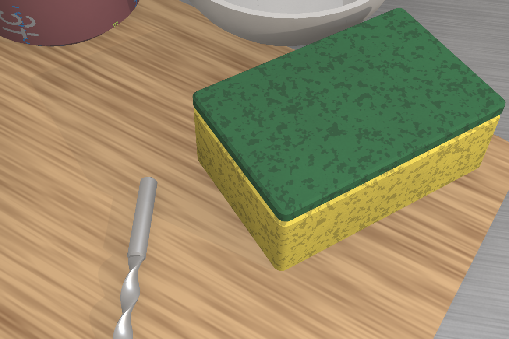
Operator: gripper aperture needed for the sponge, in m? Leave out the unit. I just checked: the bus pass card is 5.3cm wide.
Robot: 0.073
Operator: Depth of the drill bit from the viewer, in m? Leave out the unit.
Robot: 0.262
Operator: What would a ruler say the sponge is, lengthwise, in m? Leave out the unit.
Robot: 0.105
